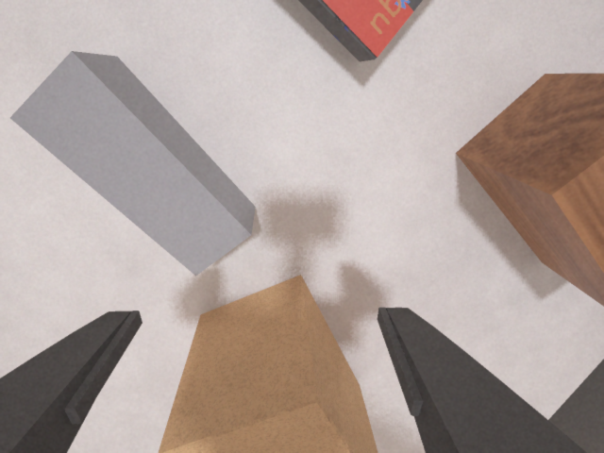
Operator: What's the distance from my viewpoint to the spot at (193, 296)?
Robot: 199 millimetres.
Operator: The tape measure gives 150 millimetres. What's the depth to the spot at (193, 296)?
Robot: 150 millimetres.
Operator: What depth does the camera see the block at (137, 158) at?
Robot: 93 millimetres.
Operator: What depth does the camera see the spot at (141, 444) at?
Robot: 199 millimetres.
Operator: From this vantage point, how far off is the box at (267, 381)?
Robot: 104 millimetres.
